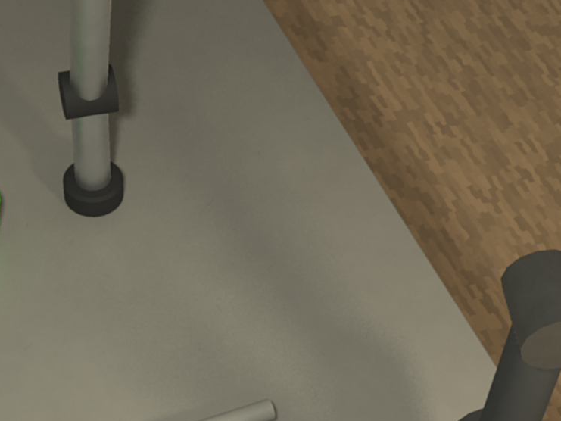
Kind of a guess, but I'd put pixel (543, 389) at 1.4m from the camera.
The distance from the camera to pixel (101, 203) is 2.15m.
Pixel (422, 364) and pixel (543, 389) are 0.39m apart.
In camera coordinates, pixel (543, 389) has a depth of 1.67m.
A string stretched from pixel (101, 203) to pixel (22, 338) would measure 0.2m.
